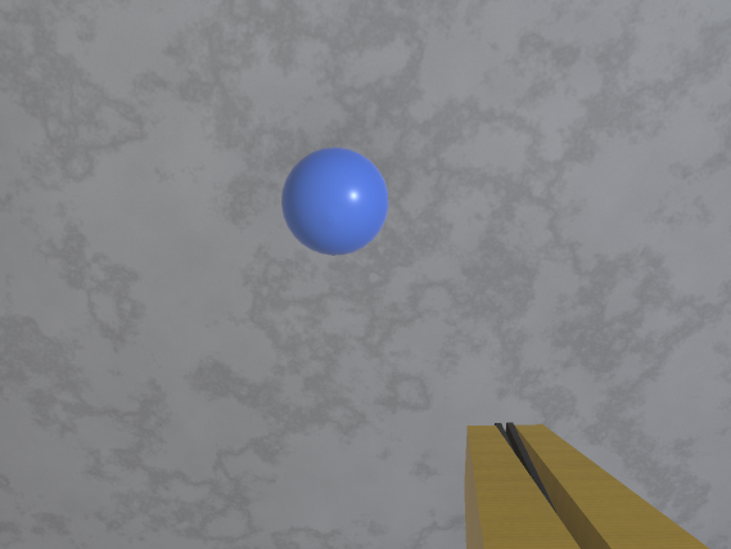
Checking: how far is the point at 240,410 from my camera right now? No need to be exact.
30 cm.
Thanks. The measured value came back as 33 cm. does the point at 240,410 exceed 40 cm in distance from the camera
Nope.
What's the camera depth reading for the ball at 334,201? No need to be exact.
23 cm.
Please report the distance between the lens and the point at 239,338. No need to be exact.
31 cm.
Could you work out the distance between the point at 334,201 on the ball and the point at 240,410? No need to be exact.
16 cm.
